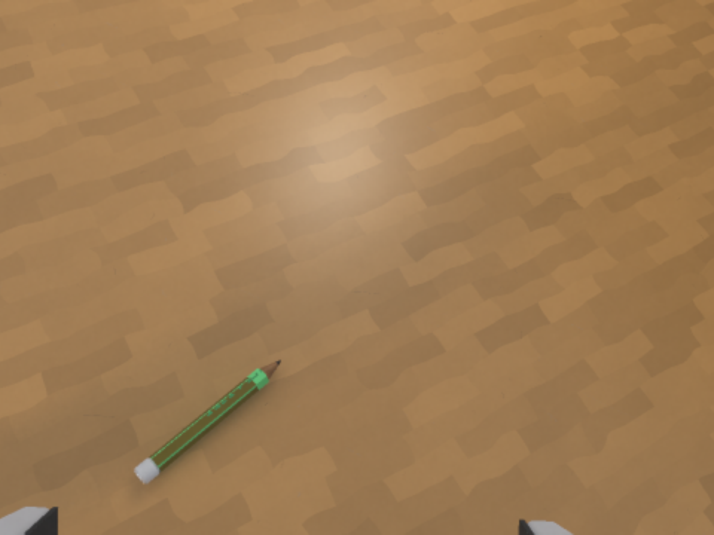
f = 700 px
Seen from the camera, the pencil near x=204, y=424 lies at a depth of 37.3 cm.
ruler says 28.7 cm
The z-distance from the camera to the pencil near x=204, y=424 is 28.7 cm.
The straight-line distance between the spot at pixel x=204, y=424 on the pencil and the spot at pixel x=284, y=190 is 12.8 cm.
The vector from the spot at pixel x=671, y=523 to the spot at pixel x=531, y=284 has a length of 12.4 cm.
